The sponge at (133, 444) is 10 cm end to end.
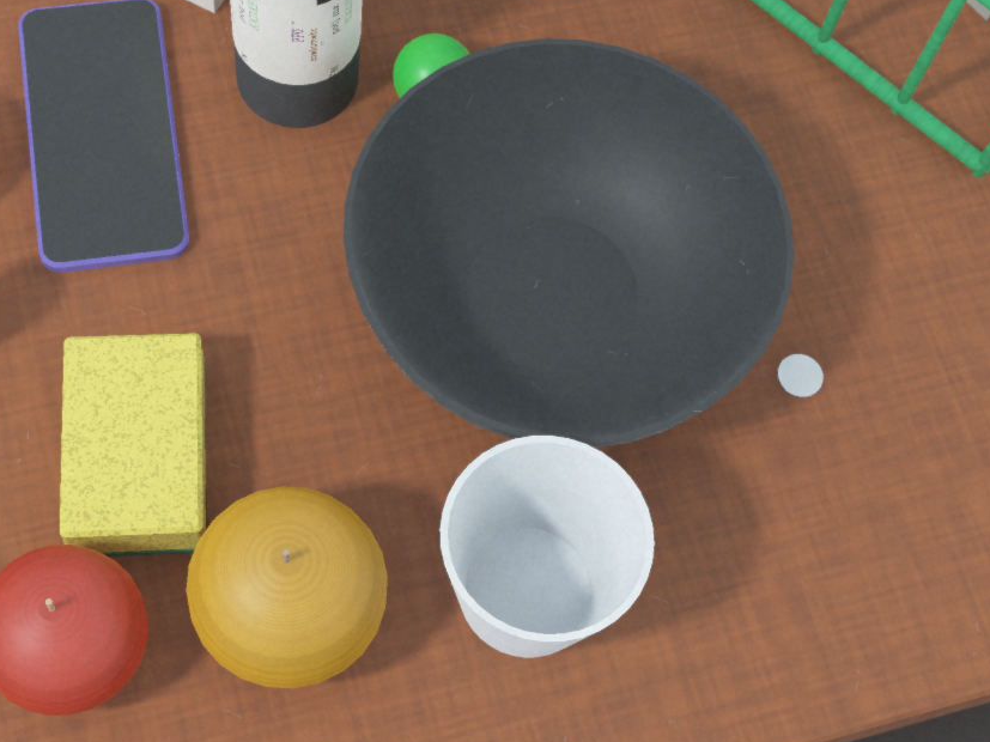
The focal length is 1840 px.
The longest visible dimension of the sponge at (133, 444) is 10 cm.
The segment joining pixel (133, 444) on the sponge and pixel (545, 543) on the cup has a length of 19 cm.
